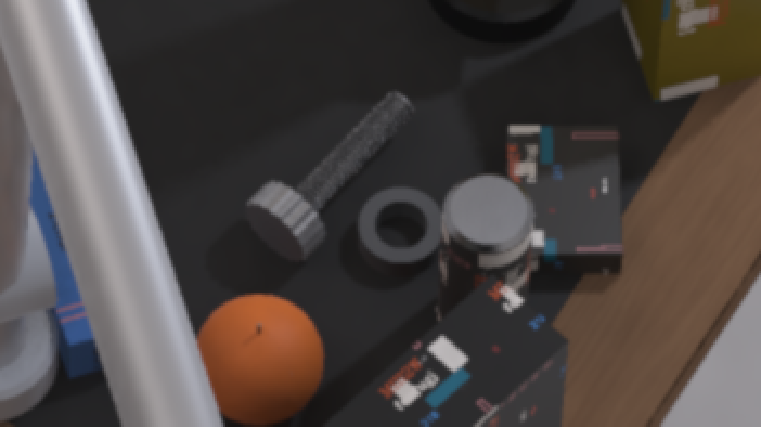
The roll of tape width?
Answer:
5 centimetres
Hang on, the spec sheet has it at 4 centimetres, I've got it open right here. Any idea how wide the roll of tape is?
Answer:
4 centimetres
